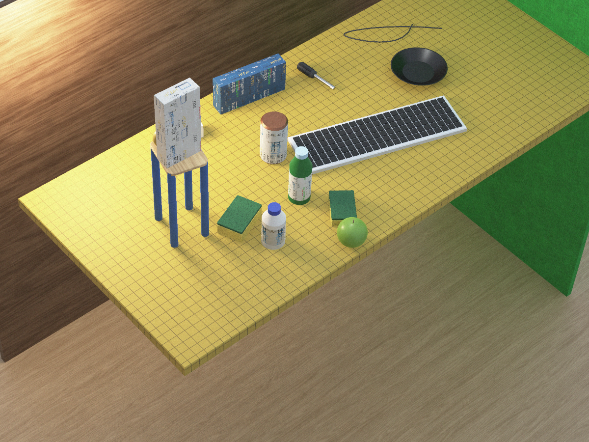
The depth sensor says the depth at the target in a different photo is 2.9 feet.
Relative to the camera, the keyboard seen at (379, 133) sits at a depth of 11.4 feet.
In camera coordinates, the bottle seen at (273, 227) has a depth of 10.4 feet.
